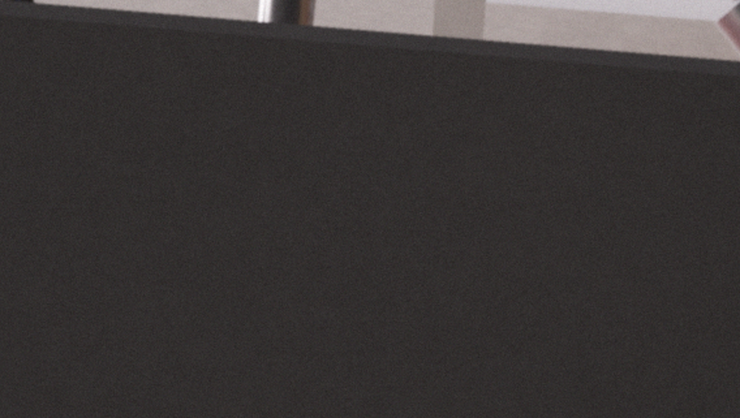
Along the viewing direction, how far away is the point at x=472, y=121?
Approx. 48.2 centimetres
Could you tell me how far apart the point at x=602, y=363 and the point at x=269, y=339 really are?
Approx. 13 centimetres
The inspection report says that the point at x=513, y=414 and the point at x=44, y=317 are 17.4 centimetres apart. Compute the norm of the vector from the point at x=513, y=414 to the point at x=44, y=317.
17.4 centimetres
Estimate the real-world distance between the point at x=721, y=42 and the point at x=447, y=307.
Approx. 453.5 centimetres
